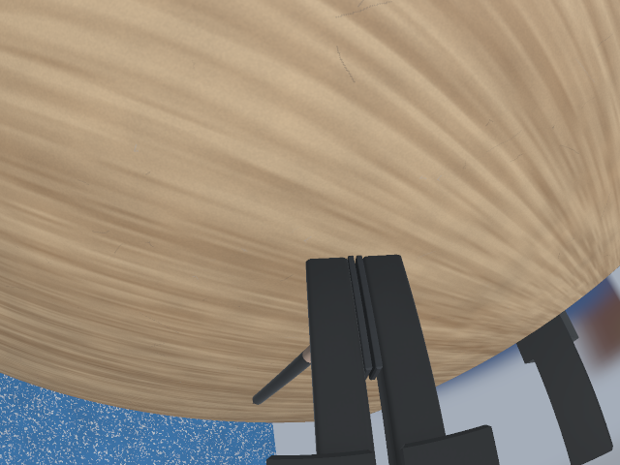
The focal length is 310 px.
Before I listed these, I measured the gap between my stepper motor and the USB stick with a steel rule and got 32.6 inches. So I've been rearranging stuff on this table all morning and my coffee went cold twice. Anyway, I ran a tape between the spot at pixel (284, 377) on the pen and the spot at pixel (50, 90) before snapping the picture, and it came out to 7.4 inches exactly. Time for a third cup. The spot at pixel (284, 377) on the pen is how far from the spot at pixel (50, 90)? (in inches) 7.4 inches
